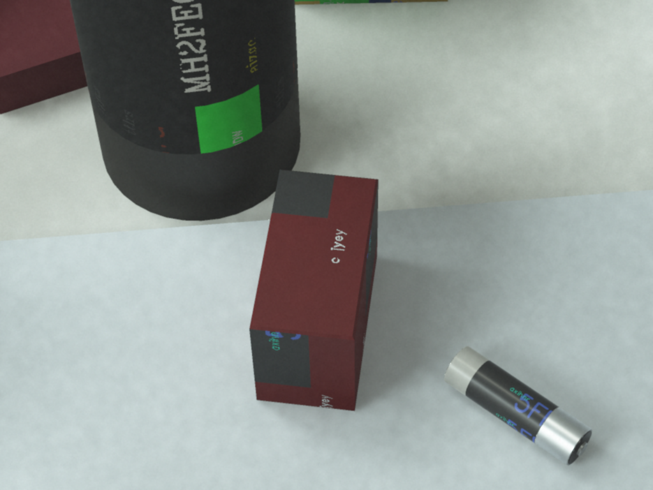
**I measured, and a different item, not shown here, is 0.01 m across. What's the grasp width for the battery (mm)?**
14 millimetres

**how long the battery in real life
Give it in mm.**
52 millimetres

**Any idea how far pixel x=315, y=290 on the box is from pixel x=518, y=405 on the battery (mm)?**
77 millimetres

